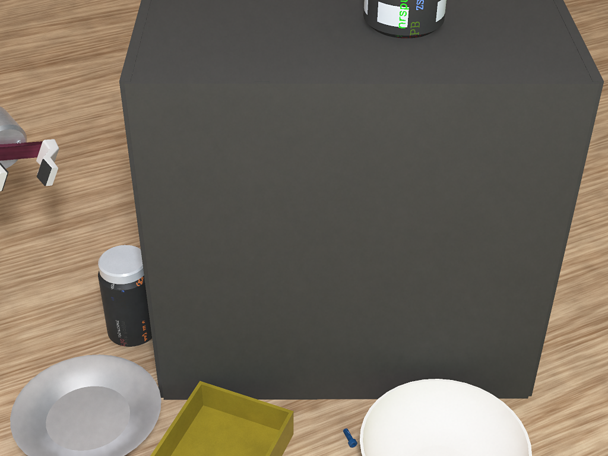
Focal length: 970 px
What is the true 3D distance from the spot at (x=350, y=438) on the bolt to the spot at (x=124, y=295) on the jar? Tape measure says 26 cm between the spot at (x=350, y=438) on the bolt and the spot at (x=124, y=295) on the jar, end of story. 26 cm
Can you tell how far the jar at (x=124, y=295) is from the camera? 95.4 cm
